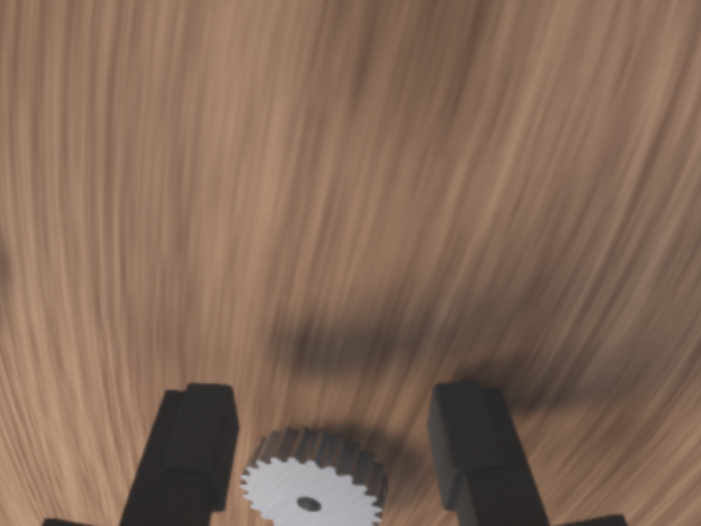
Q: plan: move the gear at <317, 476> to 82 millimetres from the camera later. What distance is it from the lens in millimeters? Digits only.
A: 110
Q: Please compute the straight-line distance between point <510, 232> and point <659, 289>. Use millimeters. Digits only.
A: 32
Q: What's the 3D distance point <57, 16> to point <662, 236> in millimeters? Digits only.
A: 124
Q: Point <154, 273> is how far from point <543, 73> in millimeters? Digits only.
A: 87
